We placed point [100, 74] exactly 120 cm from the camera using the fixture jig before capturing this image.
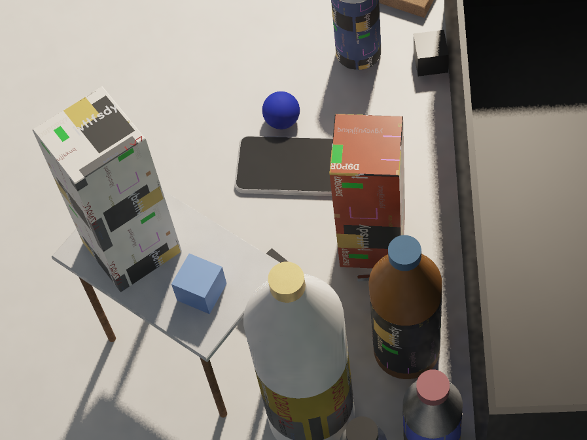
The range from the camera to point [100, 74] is 120 cm.
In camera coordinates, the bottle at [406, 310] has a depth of 94 cm.
